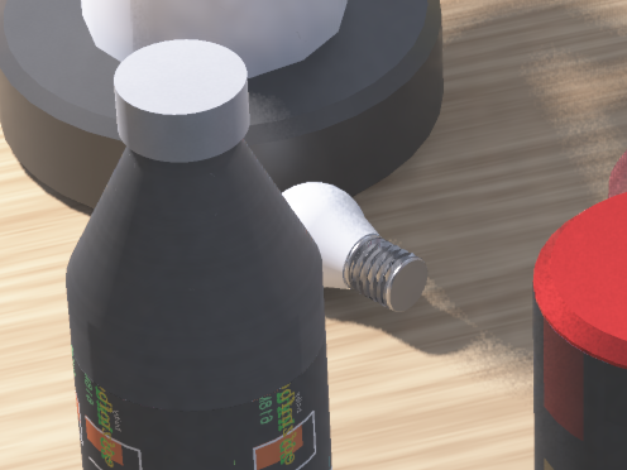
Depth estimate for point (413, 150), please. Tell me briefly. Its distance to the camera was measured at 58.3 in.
58.3 in from the camera.

